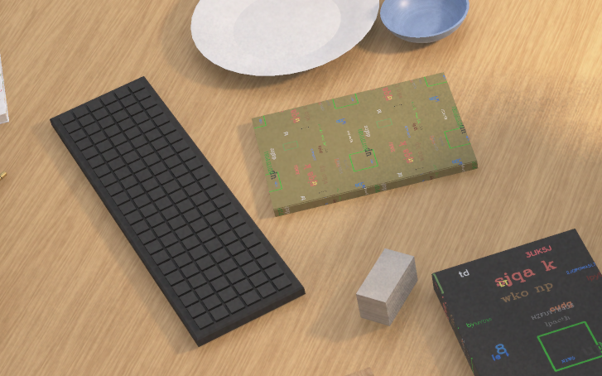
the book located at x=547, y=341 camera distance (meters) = 1.7
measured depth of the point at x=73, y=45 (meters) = 2.2
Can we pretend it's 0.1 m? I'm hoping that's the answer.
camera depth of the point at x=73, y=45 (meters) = 2.2
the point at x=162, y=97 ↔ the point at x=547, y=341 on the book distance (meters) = 0.6
